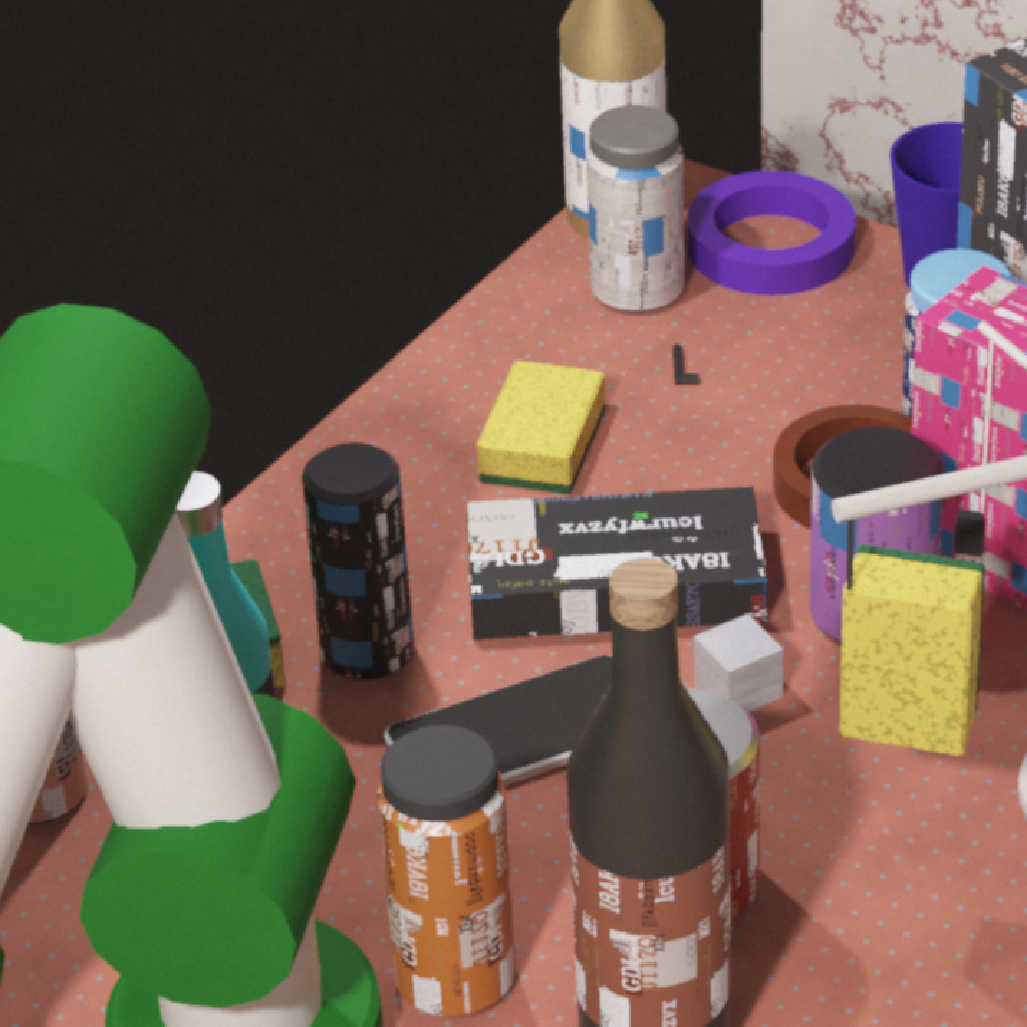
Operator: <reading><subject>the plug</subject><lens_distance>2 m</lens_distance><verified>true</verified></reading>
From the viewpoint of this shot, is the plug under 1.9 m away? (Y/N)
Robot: N
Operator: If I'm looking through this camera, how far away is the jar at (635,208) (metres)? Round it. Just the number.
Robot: 2.3
